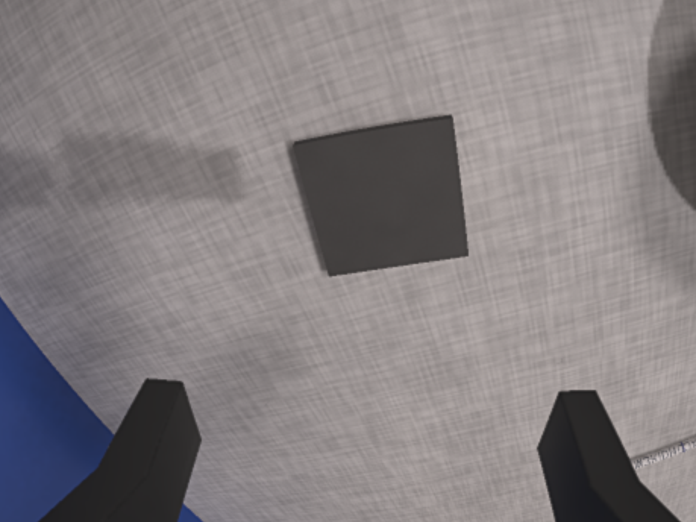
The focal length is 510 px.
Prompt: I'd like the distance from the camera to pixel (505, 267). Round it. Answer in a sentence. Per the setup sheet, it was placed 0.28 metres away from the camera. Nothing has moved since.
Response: It's 0.28 metres away.

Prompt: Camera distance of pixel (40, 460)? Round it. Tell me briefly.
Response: 0.34 metres.

